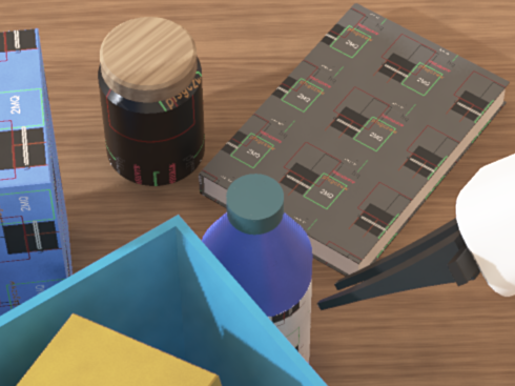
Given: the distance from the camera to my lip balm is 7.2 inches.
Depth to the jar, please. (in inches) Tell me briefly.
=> The jar is at a depth of 43.5 inches.
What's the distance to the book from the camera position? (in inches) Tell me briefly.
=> The camera is separated from the book by 46.2 inches.
